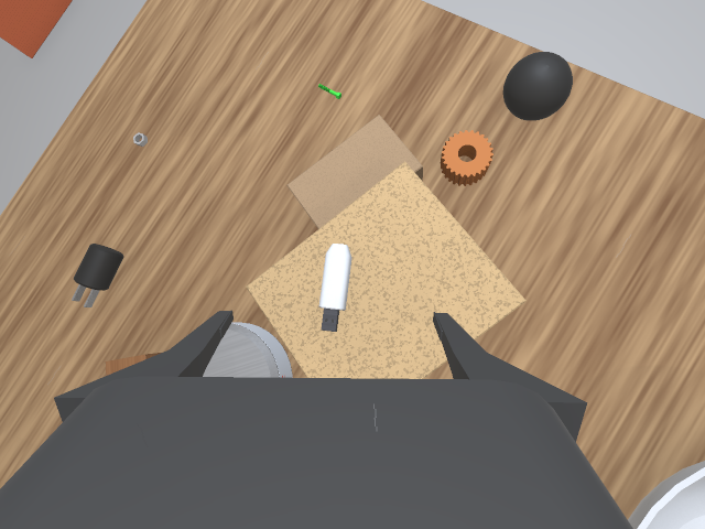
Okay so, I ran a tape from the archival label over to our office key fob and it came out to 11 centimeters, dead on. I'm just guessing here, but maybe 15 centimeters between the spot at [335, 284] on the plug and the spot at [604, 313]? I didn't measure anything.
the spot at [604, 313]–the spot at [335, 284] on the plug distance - 18 centimeters
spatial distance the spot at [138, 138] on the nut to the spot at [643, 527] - 43 centimeters
